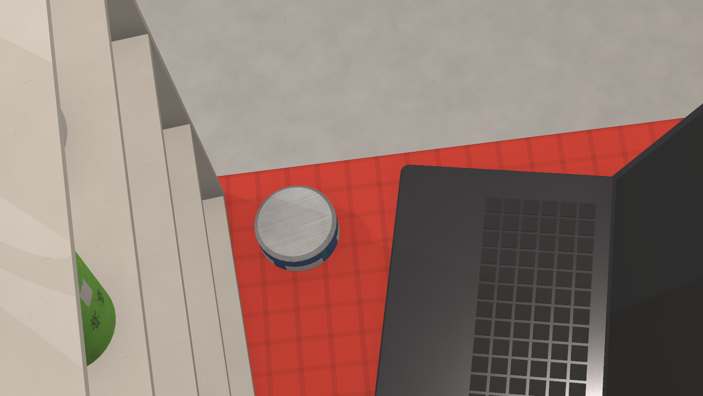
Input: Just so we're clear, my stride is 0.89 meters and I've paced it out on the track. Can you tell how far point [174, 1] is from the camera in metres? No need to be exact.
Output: Roughly 2.5 meters.
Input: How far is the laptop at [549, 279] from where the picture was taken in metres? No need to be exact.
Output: Roughly 1.4 meters.
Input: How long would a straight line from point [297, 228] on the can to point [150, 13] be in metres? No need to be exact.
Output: Roughly 1.1 meters.
